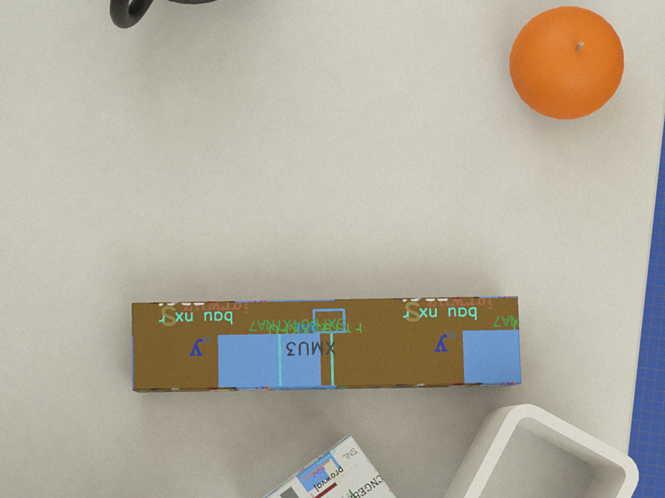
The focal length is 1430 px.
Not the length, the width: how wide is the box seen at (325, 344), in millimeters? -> 47
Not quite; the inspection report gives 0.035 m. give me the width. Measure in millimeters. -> 35
